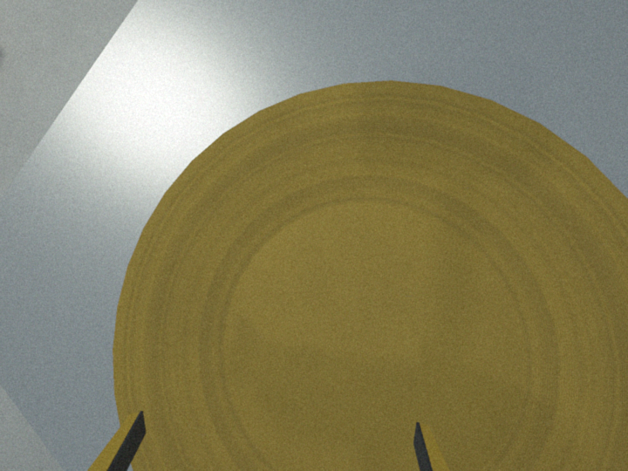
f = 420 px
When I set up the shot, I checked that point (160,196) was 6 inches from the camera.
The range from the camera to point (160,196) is 6 inches.
